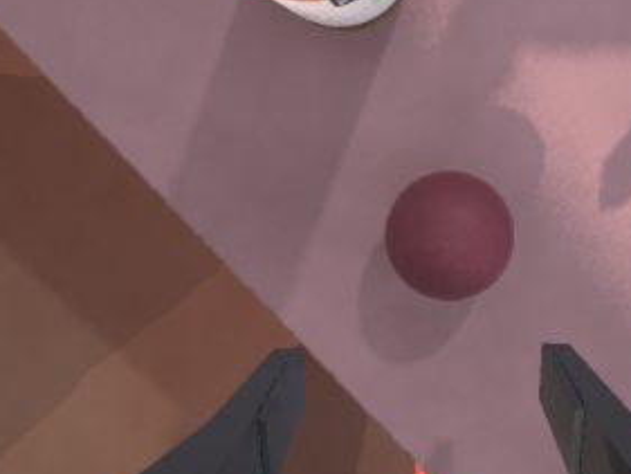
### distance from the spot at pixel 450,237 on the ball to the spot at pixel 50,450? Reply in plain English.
From the spot at pixel 450,237 on the ball to the spot at pixel 50,450 it is 30.2cm.

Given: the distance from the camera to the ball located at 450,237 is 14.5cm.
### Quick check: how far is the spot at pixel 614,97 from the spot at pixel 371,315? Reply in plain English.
Taking depth into account, the spot at pixel 614,97 and the spot at pixel 371,315 are 11.4cm apart.

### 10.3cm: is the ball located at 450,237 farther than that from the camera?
yes

